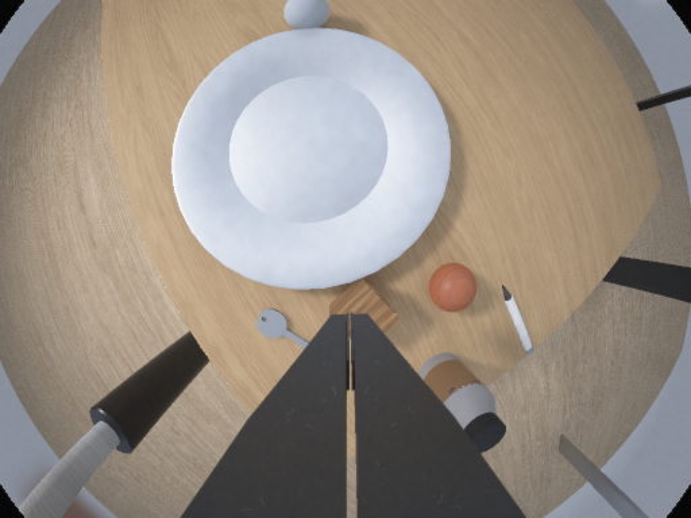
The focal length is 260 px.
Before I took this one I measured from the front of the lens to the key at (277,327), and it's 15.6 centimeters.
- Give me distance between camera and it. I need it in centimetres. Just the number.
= 15.6
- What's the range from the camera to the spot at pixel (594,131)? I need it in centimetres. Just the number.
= 15.5
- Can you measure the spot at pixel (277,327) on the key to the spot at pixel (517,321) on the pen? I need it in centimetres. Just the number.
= 17.5
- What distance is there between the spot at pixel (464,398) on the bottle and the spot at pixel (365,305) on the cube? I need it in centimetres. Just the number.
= 7.7
